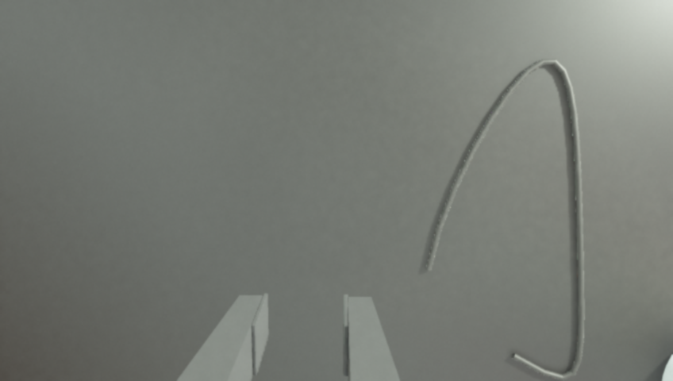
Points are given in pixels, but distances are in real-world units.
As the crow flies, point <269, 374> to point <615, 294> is 231 millimeters.
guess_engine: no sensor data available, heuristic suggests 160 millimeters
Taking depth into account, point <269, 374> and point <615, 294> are 231 millimeters apart.
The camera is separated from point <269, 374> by 322 millimeters.
